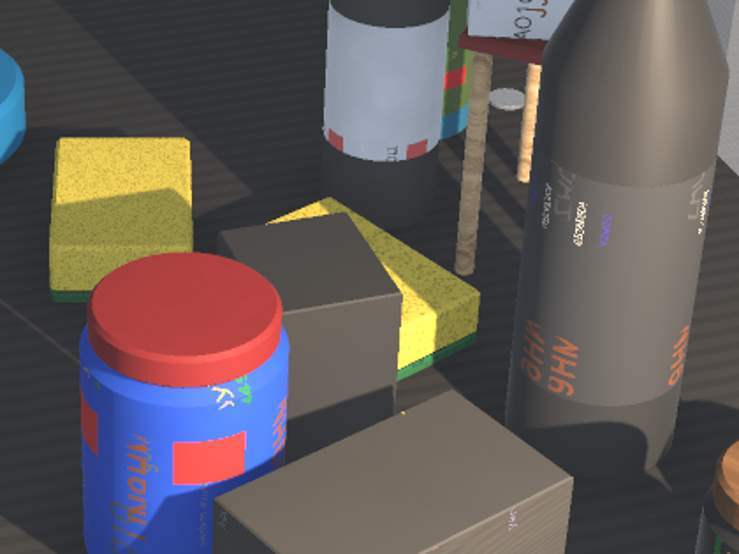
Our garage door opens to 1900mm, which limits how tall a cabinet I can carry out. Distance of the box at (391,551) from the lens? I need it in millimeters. 840mm
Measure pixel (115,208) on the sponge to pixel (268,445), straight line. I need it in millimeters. 250mm
